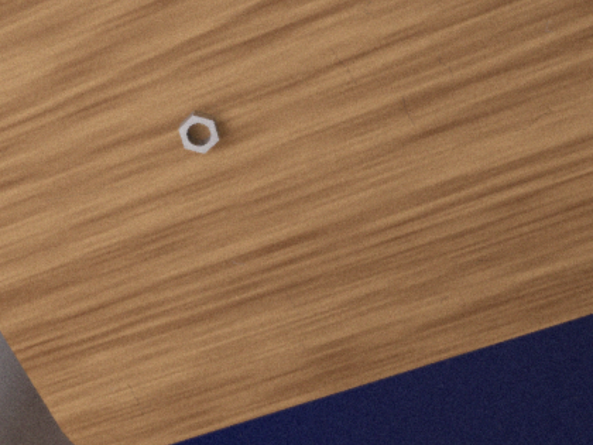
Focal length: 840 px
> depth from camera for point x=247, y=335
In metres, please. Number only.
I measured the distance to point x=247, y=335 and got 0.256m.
0.256
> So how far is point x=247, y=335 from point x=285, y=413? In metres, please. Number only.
1.047
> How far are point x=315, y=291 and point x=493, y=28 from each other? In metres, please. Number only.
0.09
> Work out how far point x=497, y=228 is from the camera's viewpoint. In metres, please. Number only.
0.242
